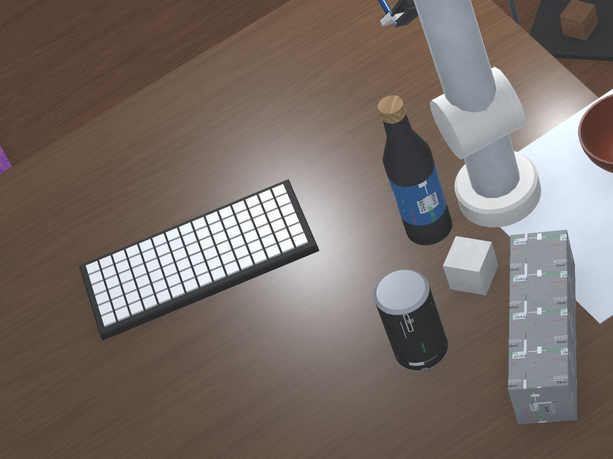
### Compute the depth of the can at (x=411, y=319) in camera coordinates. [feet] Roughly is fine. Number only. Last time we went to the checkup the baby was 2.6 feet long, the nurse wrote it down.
7

